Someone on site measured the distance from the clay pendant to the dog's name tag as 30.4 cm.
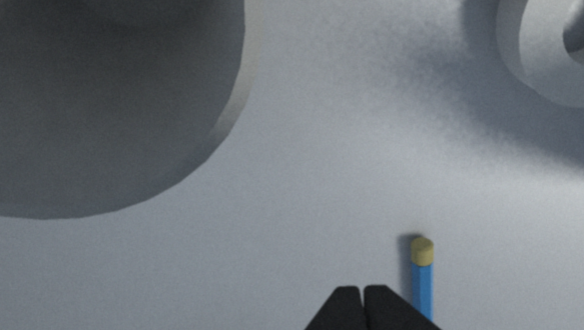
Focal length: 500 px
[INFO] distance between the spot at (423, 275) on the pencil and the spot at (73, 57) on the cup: 16.8 cm.
